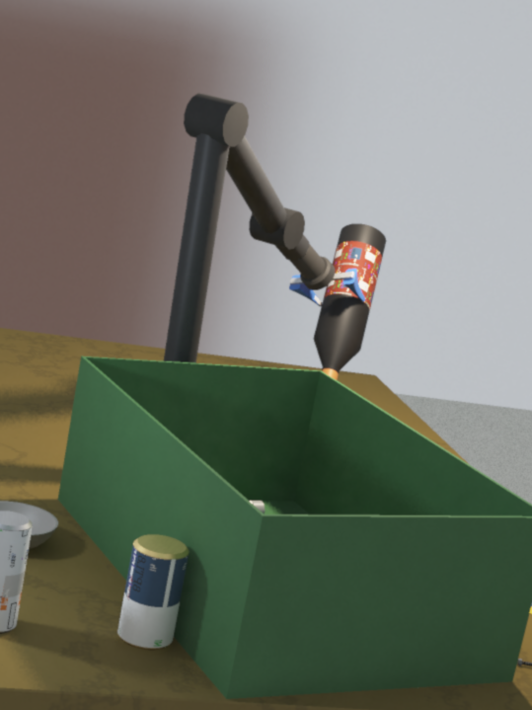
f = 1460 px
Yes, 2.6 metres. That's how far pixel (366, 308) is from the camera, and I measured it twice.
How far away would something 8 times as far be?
It works out to 20.8 metres.

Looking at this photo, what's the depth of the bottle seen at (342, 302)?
The z-distance from the camera to the bottle seen at (342, 302) is 2.58 metres.

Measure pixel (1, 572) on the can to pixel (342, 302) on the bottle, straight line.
Taking depth into account, pixel (1, 572) on the can and pixel (342, 302) on the bottle are 1.09 metres apart.

